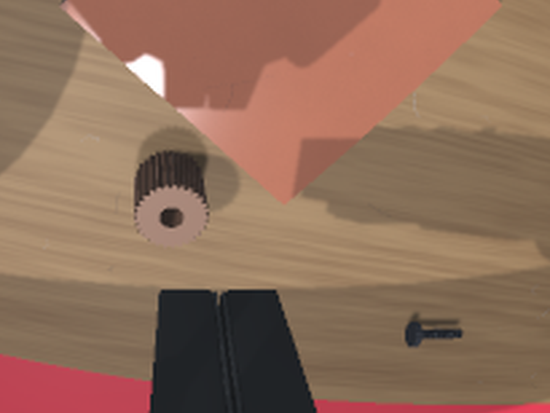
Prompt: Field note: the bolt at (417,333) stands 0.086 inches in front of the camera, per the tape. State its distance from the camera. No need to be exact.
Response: About 9 inches, going by the photo. Is 0.086 inches a typo?

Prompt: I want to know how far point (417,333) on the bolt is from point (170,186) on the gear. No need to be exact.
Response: about 5 inches

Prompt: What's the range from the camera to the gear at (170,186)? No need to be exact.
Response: about 7 inches

